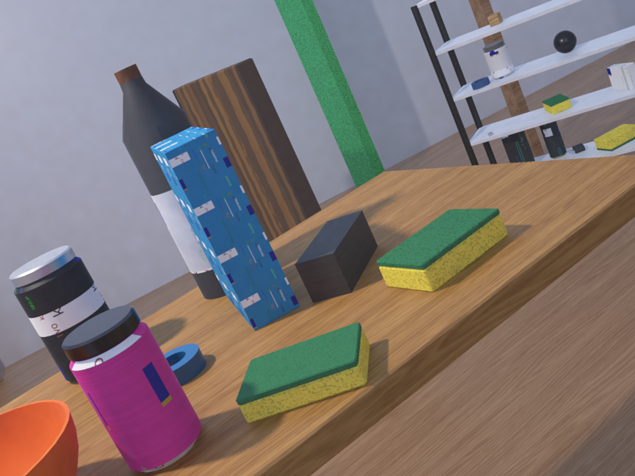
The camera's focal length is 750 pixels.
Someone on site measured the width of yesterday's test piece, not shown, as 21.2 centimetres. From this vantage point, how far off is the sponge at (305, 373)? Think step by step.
Actual span ≈ 11.6 cm
Edges: (236, 397), (368, 350)
Span in pixels = √((368 - 236)² + (397 - 350)²) = 140 px
Distance = focal length × actual span / span in pixels = 750 × 11.6 / 140 = 62.1 cm
